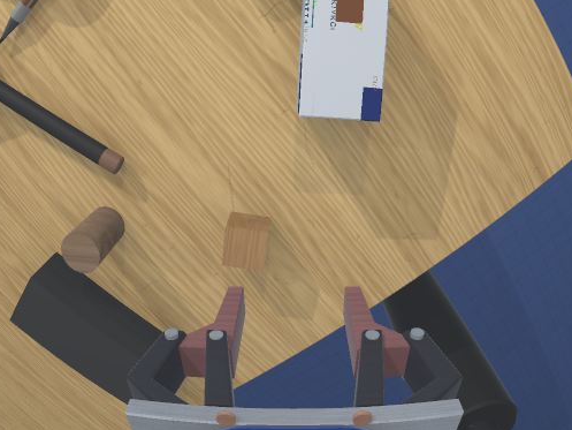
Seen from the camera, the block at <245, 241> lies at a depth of 25.1 centimeters.
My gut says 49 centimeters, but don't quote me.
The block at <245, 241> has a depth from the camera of 25.1 centimeters.
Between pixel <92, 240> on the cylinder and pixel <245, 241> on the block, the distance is 9.4 centimeters.
